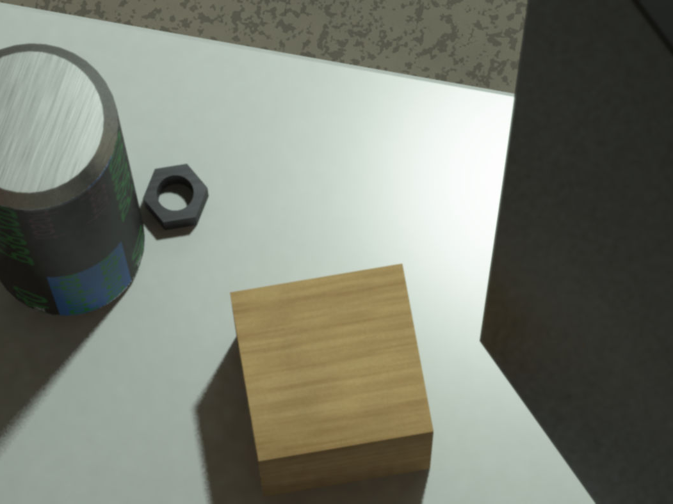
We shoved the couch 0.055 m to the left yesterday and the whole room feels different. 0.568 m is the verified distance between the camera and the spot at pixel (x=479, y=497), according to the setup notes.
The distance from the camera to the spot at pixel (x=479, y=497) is 0.568 m.
